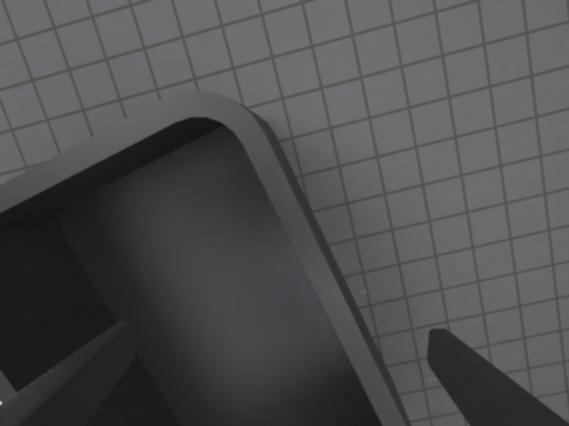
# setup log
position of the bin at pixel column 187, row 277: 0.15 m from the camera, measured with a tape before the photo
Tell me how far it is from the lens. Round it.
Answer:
0.15 m
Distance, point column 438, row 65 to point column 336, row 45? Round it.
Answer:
0.04 m
